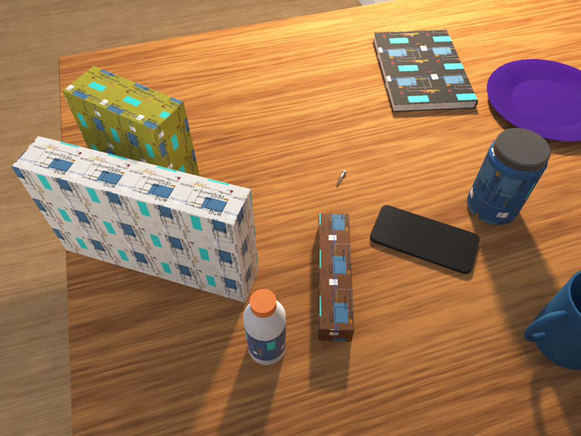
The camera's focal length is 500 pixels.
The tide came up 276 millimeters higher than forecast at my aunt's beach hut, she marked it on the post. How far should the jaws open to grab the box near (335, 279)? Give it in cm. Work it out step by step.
Depth ~ 68.9 cm
Edges: (318, 277), (351, 277)
Size in pixels = 351 - 318 = 33 px
Actual size = depth * size in pixels / focal length = 68.9 * 33 / 500 = 4.5 cm
